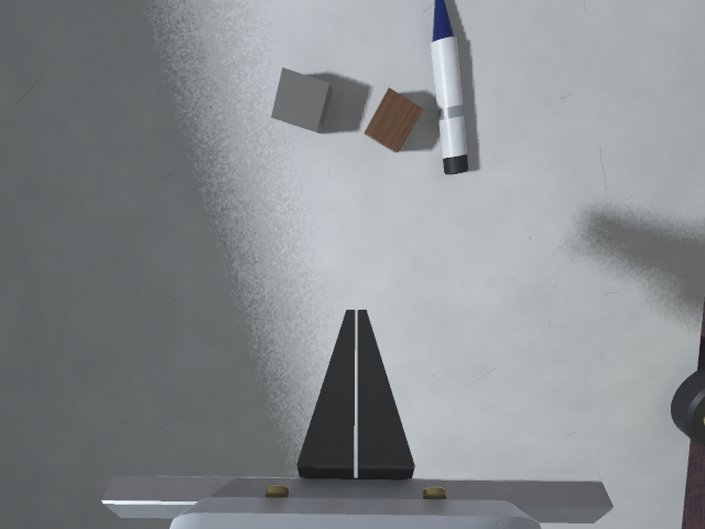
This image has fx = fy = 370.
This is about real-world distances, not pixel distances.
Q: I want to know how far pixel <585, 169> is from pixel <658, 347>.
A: 18.6 centimetres.
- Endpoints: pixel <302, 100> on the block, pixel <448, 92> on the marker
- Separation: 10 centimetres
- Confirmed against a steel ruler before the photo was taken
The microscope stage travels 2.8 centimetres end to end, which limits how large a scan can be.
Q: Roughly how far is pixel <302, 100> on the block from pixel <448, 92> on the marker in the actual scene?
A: 10 centimetres.
